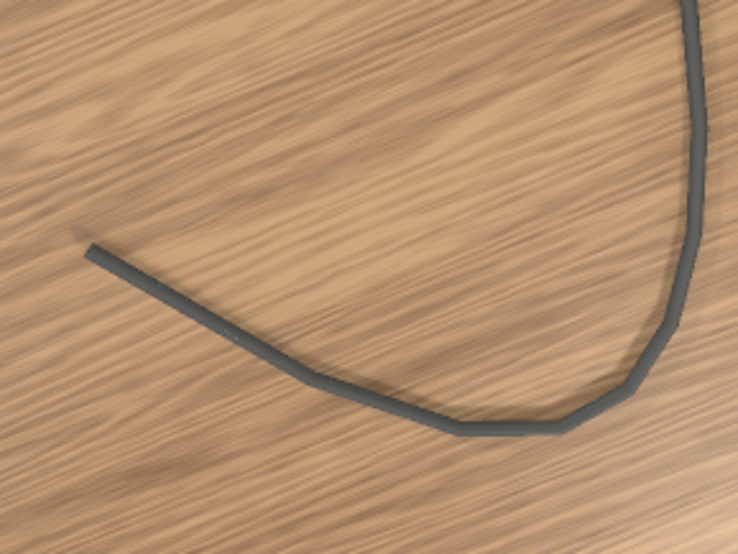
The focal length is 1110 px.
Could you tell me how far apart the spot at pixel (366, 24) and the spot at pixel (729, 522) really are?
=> 0.208 m.
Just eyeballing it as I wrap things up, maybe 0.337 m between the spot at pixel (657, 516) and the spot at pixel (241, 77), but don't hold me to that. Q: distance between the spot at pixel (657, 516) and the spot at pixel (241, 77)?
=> 0.199 m.
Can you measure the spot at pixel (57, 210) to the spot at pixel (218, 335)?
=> 0.059 m.
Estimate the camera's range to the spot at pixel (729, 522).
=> 0.374 m.
